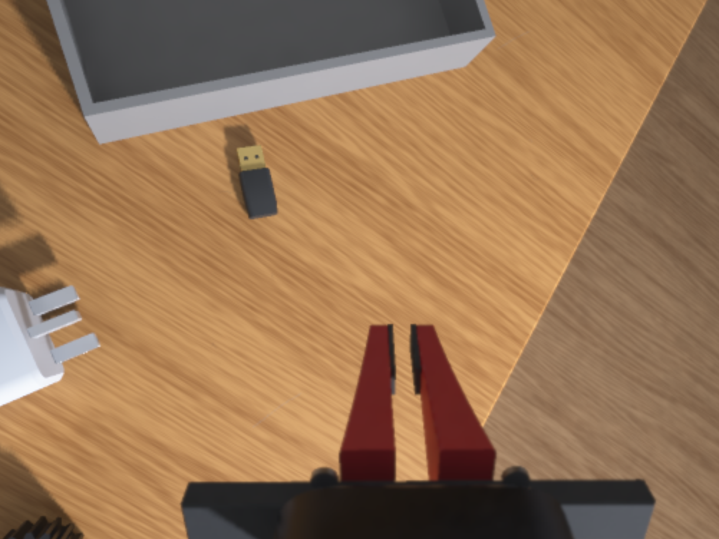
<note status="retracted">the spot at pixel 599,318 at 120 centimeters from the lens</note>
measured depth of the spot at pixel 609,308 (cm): 134
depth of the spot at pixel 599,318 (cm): 133
